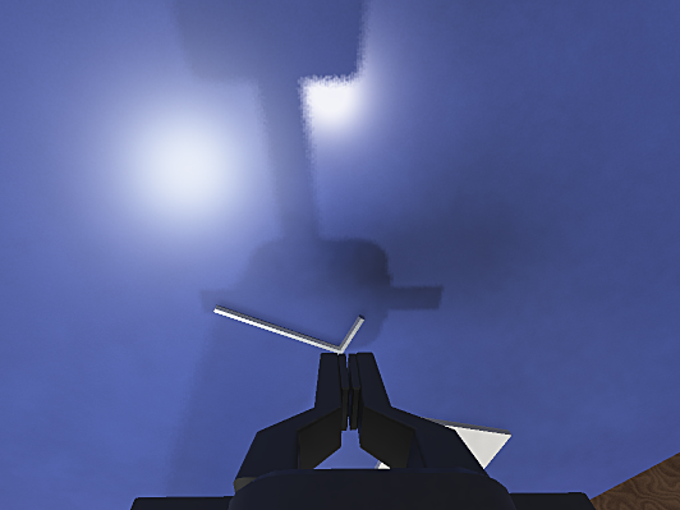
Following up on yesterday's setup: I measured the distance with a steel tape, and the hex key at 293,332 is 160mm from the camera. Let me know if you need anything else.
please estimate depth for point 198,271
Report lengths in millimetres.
Roughly 144mm.

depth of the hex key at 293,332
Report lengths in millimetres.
160mm.

